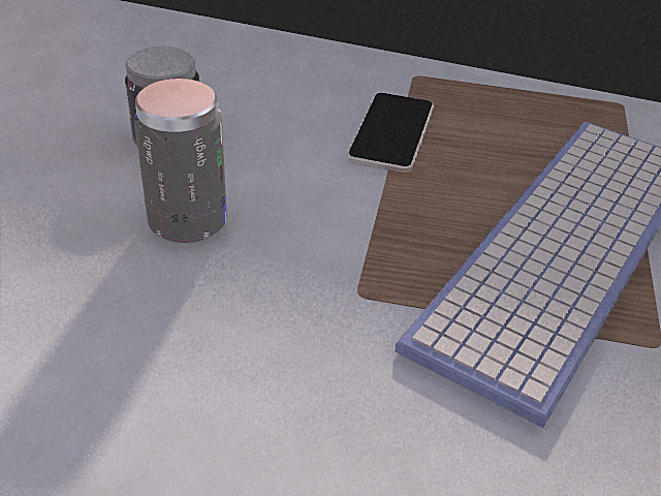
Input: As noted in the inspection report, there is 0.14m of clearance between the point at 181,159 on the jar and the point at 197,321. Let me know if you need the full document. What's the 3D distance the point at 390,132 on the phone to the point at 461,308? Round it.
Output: 0.29m.
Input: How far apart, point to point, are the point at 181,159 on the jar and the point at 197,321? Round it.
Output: 0.14m.
